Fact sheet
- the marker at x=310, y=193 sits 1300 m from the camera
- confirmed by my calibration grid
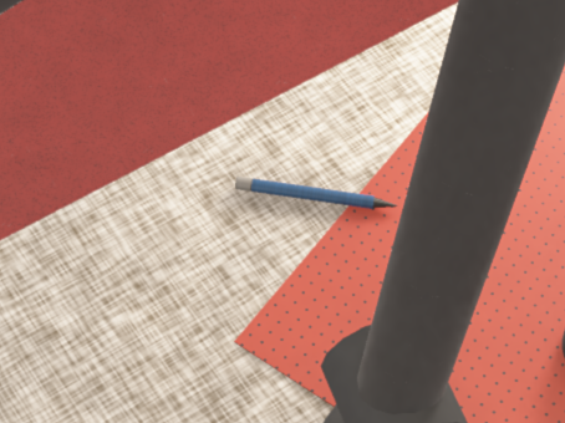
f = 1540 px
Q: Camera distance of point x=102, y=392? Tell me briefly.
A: Looks like 1215 mm.
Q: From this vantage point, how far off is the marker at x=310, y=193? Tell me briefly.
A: I think there's been a mix-up: it looks like 1309 mm, not 1300 m.
